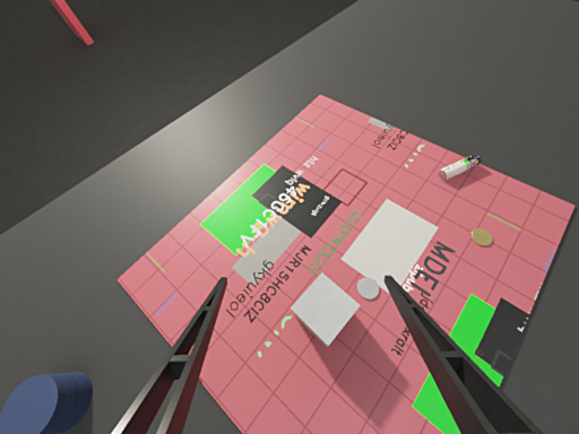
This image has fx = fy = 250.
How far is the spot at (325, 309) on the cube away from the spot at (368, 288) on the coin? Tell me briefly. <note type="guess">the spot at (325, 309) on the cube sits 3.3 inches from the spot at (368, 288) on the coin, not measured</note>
Approximately 2.6 inches.
